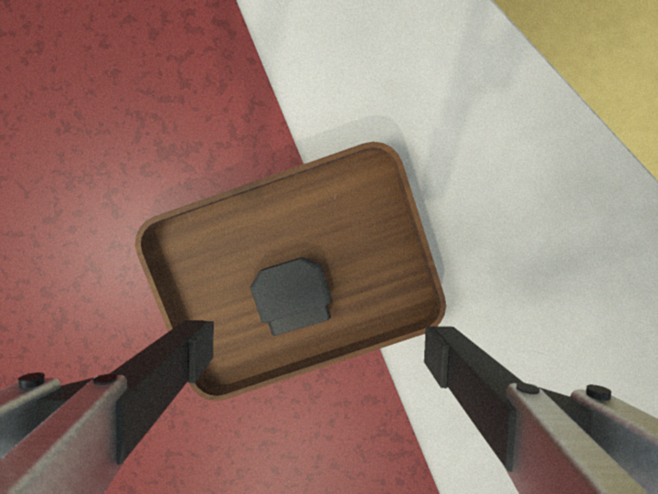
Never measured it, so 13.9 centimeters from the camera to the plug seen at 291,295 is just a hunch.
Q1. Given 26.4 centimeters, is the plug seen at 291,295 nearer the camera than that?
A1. Yes.

